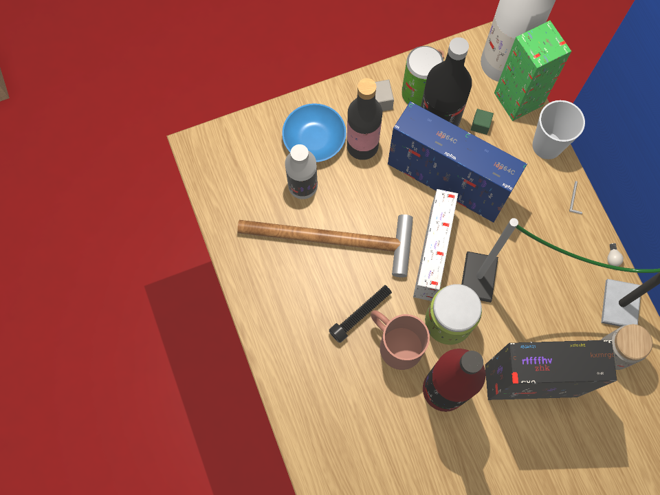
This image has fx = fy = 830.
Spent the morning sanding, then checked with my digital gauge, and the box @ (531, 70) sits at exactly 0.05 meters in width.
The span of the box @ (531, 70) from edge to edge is 0.05 meters.
